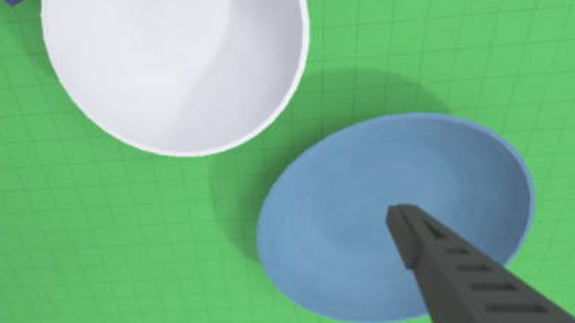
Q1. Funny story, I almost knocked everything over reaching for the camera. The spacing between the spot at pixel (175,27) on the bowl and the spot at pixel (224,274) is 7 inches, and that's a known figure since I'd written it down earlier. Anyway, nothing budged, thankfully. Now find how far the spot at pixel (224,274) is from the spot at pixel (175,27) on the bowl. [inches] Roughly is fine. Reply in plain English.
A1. Straight line: 7 inches.

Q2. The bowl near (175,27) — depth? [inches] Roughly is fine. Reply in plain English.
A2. 9 inches.

